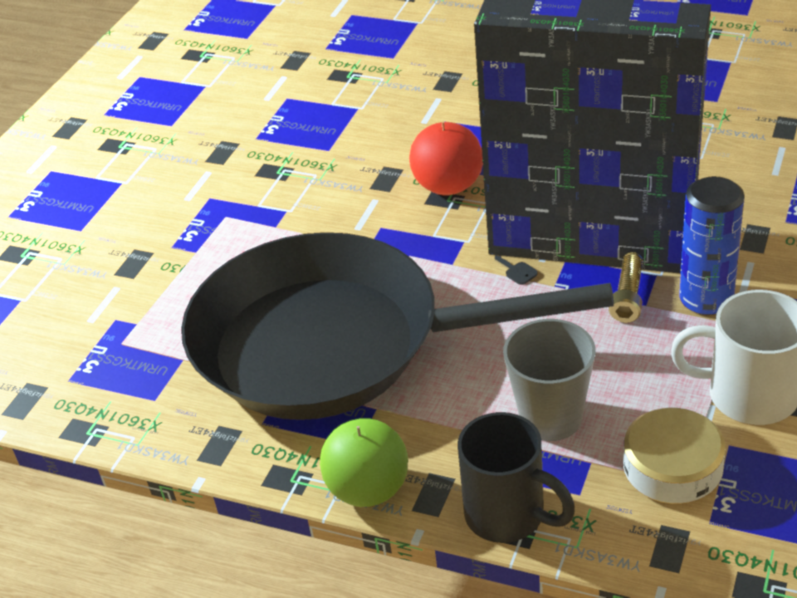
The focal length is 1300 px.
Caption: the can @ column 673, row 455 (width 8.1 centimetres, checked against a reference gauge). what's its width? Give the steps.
Real size = 8.1 cm (from the question)
So the width is 8.1 cm.
